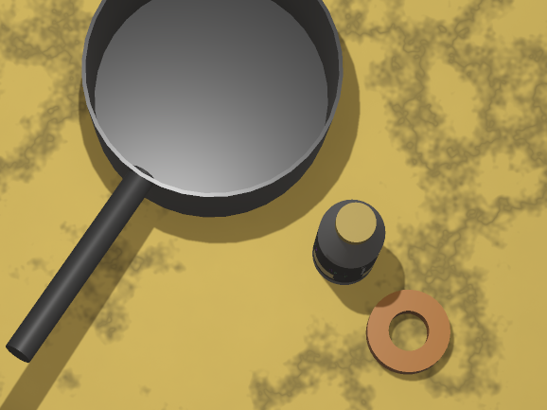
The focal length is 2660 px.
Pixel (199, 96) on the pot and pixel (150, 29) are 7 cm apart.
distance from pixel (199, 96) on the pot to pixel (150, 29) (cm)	7
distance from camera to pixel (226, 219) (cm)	223
